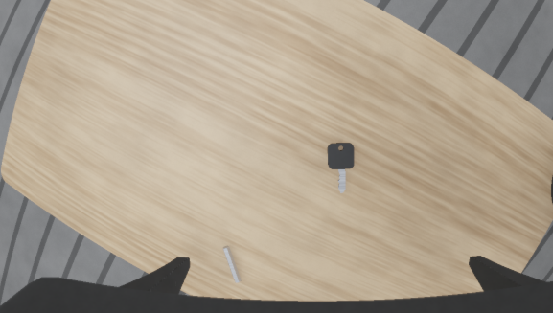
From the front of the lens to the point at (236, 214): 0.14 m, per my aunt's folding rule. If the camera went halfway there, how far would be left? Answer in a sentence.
Going by the figure you gave, it's 0.07 m.
